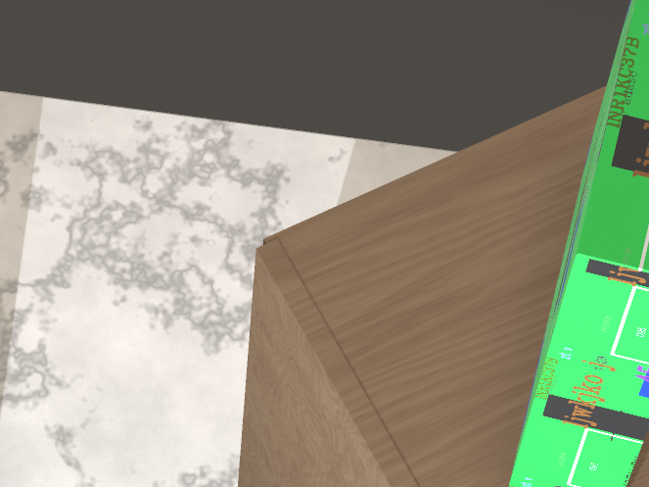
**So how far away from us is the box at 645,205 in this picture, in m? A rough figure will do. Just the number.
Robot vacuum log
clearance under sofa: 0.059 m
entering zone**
1.3

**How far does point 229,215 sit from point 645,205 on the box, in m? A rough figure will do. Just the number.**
0.9

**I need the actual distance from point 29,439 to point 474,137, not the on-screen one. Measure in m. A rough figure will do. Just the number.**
1

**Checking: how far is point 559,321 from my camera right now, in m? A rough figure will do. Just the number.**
1.4

